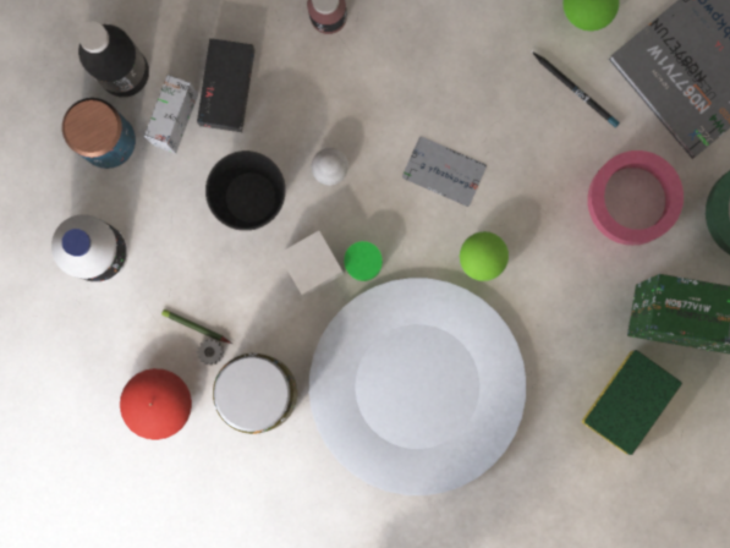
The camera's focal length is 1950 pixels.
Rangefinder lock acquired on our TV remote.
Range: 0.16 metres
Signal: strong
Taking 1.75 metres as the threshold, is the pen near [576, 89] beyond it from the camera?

Yes.

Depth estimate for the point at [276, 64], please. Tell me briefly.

Around 2.28 metres.

